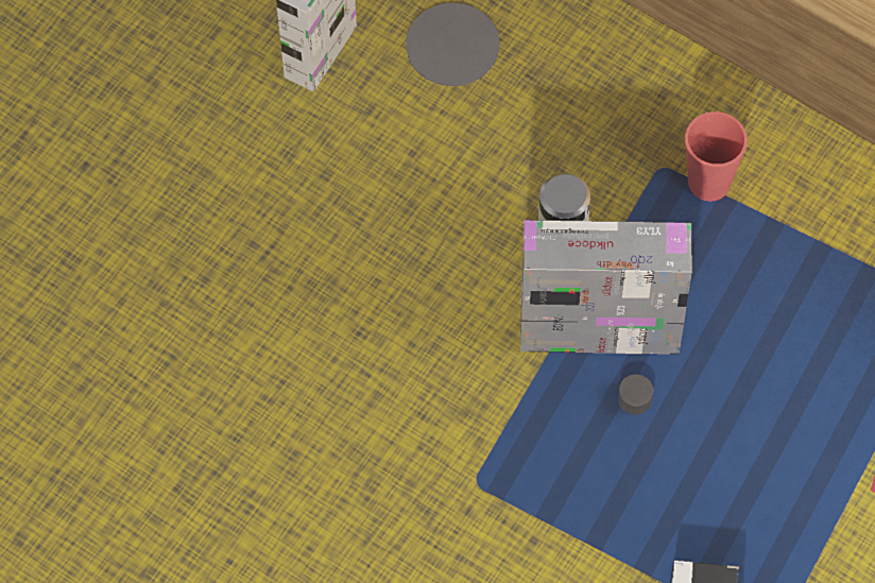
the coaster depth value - 3.45m.
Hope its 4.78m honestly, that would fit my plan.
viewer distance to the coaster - 3.45m.
